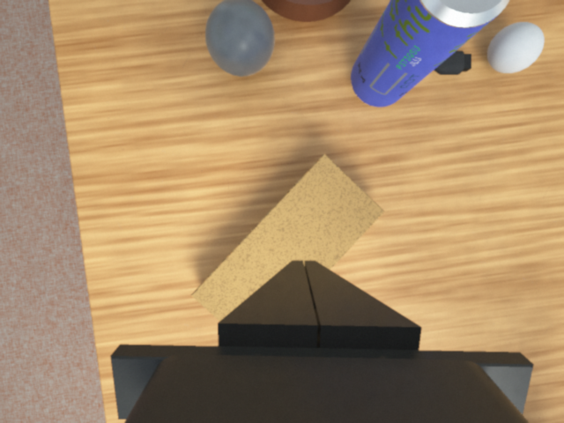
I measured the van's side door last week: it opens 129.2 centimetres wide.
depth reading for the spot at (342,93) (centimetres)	28.6
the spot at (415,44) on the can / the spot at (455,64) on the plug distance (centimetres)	12.6
